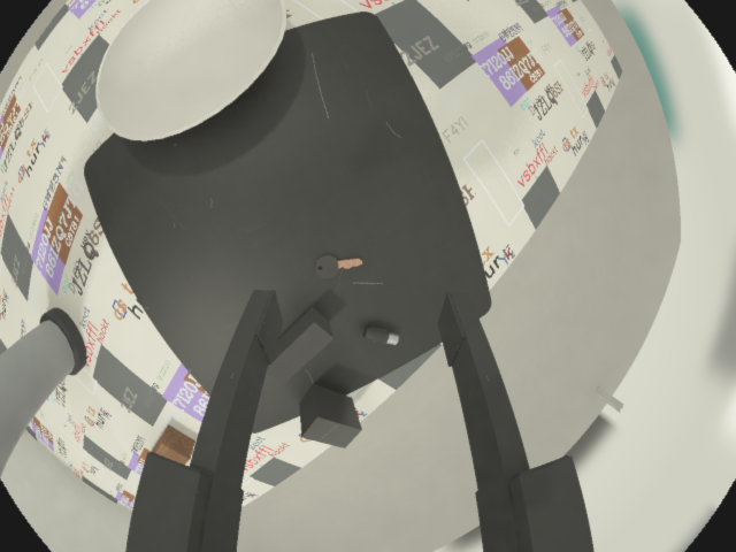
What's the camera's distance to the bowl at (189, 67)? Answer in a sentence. The bowl at (189, 67) has a depth from the camera of 143 millimeters.
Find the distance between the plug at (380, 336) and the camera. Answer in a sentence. The scene depth at the plug at (380, 336) is 250 millimeters.
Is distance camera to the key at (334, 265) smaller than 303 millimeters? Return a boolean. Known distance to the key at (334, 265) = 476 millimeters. False
